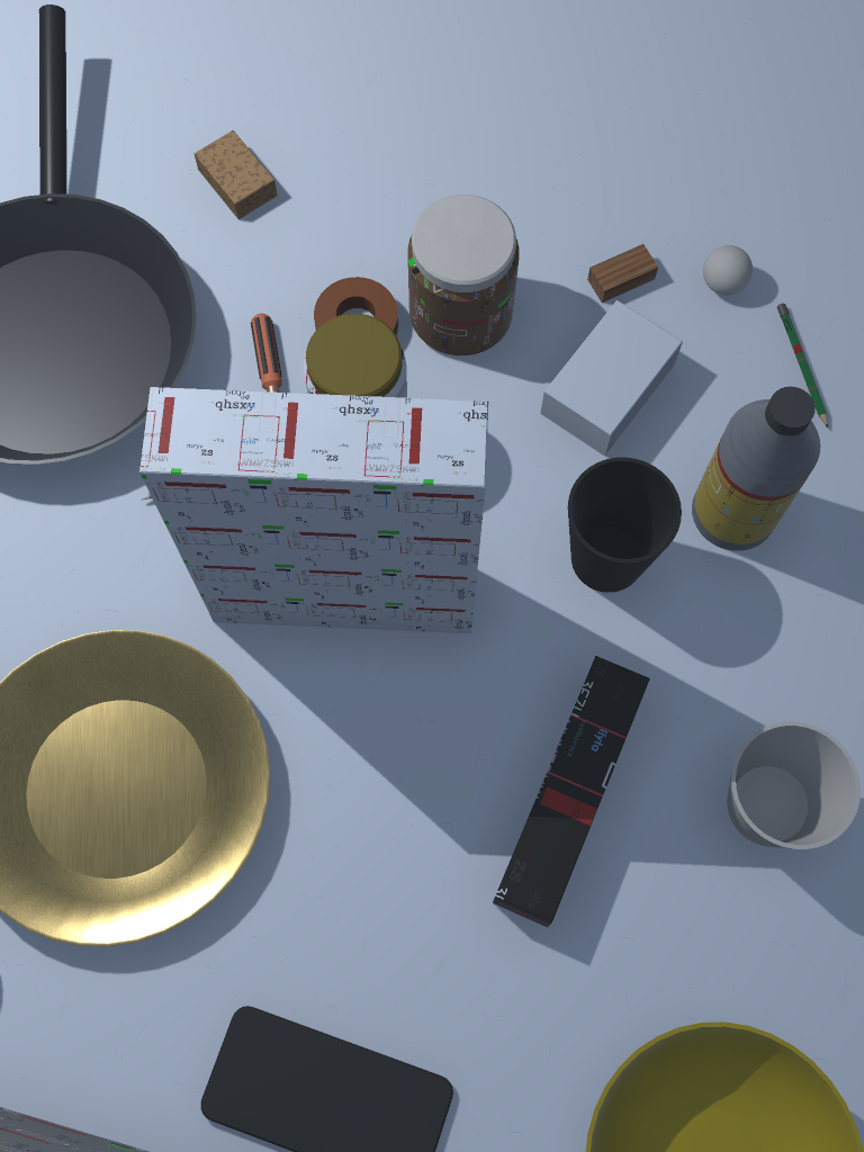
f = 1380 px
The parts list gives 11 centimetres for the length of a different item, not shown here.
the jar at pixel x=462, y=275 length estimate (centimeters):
12.8
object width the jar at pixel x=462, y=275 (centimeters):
8.2
